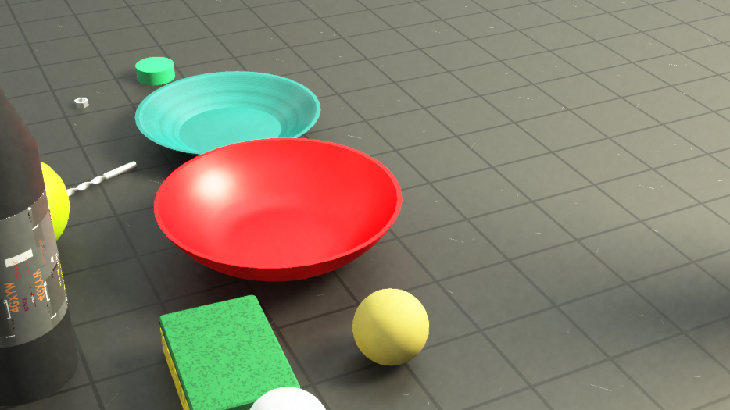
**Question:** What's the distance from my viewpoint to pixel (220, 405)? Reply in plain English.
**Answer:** The z-distance from the camera to pixel (220, 405) is 51.4 cm.

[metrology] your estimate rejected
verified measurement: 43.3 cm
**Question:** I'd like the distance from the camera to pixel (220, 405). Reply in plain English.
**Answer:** The depth of pixel (220, 405) is 43.3 cm.

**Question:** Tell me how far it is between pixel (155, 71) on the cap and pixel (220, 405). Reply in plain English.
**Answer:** As the crow flies, pixel (155, 71) on the cap to pixel (220, 405) is 36.6 cm.

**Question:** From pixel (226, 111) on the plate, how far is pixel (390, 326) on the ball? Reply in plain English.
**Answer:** In the real scene, pixel (226, 111) on the plate and pixel (390, 326) on the ball are separated by 28.6 cm, point to point.

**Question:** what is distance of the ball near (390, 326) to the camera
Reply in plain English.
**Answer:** Measured from the camera, the ball near (390, 326) is 46.5 cm away.

